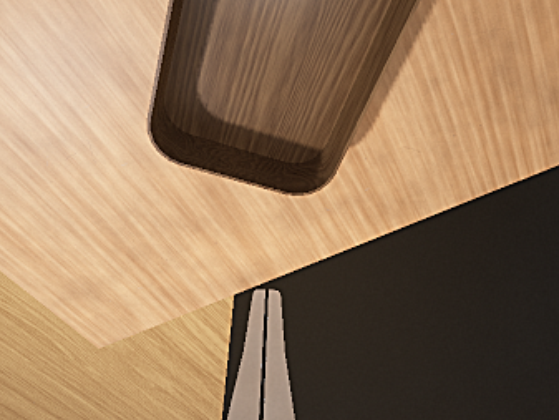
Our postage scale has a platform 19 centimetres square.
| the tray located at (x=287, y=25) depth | 30 centimetres |
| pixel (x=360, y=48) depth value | 31 centimetres |
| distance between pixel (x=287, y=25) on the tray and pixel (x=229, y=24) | 4 centimetres |
